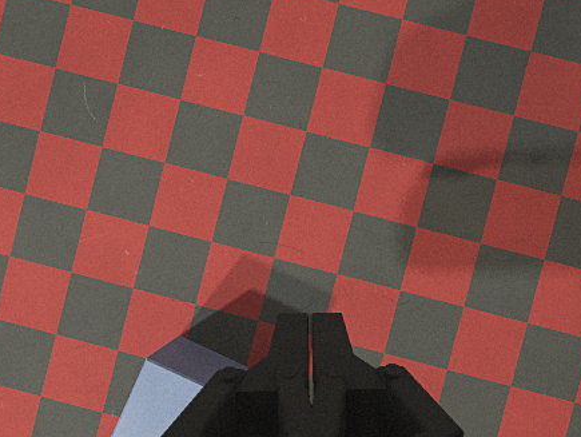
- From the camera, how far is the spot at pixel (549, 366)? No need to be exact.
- 24 centimetres.
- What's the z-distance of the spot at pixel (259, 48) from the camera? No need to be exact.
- 25 centimetres.
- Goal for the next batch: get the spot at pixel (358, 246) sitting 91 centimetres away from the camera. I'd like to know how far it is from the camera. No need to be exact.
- 25 centimetres.
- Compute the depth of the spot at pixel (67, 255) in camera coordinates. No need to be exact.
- 26 centimetres.
